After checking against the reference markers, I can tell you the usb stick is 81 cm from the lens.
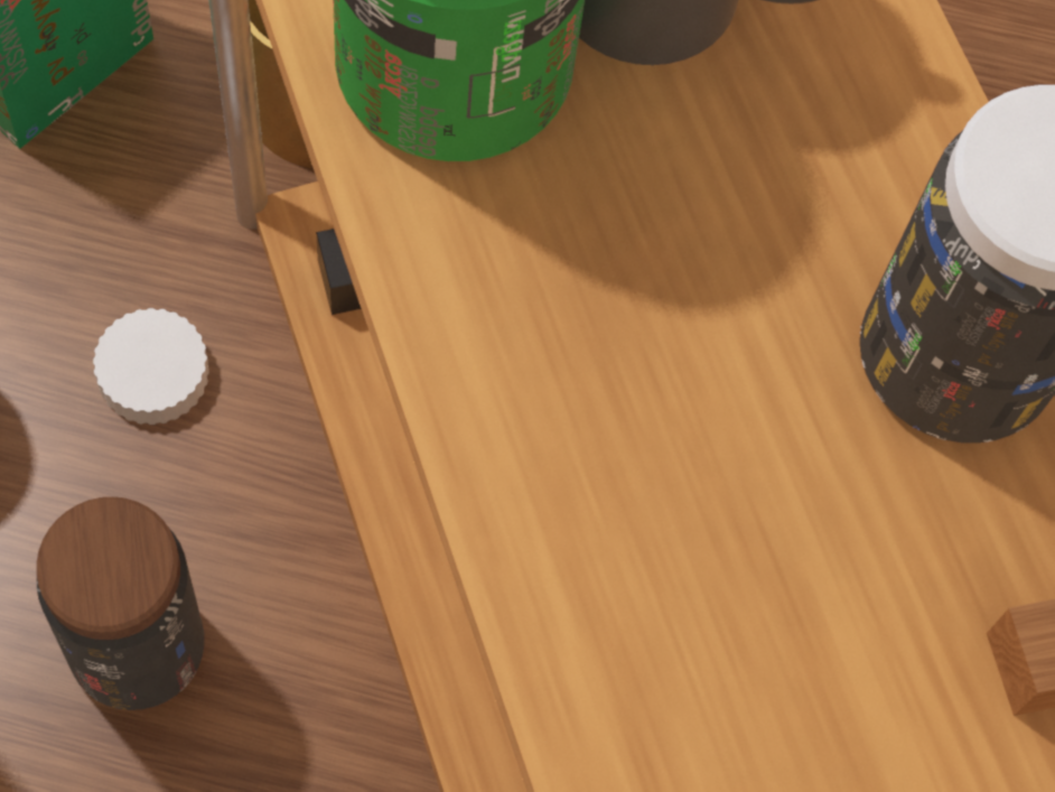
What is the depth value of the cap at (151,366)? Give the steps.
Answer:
Physical span ≈ 5.5 cm
Edges: (97, 384), (205, 348)
Span in the image = √((205 − 97)² + (384 − 348)²) = 114 px
Focal length ≈ 2130 px
Depth = focal length × physical span ÷ span in the image = 2130 × 5.5 ÷ 114 = 102.8 cm
